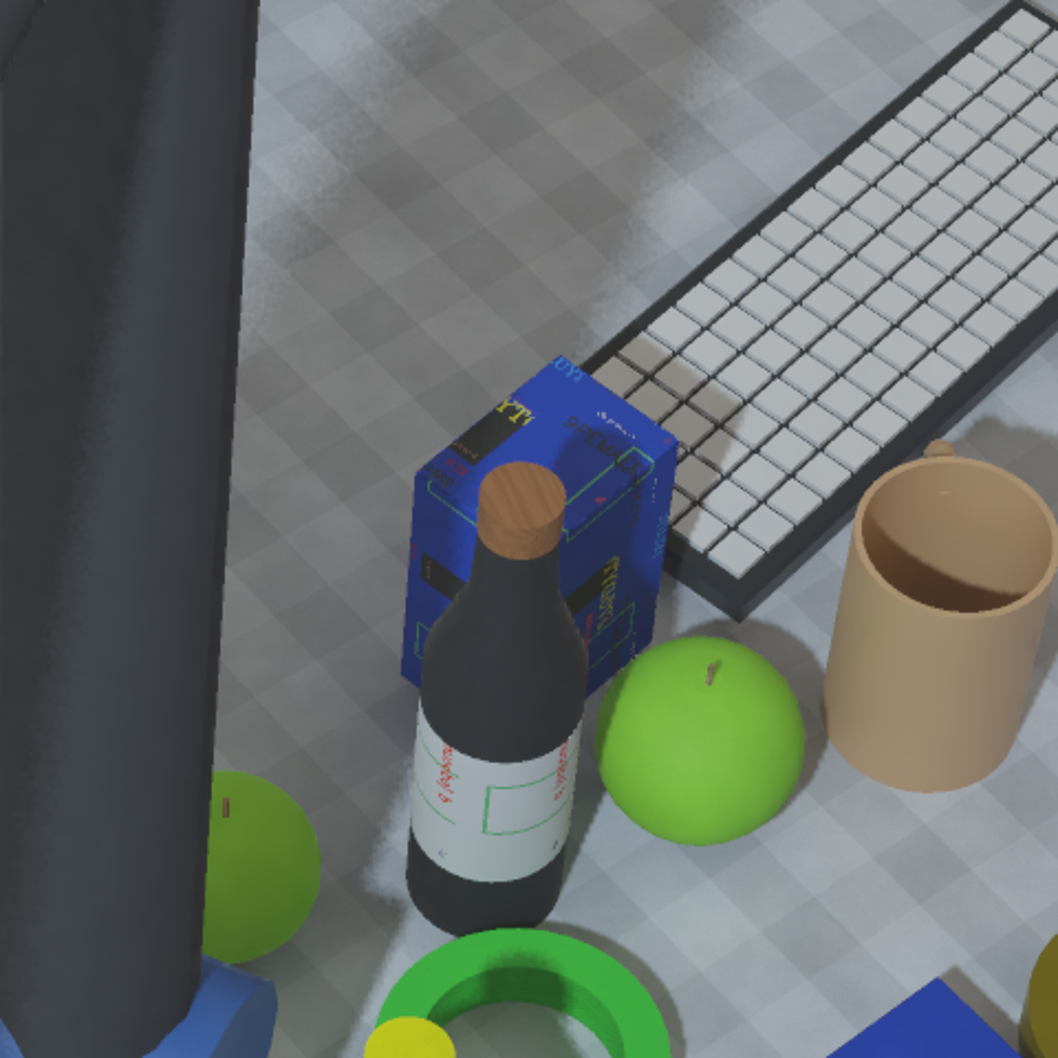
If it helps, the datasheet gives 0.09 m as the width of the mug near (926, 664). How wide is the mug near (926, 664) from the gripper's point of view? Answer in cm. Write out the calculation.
Real size ≈ 9.0 cm (your figure)
No estimate is needed, so the answer is 9.0 cm.
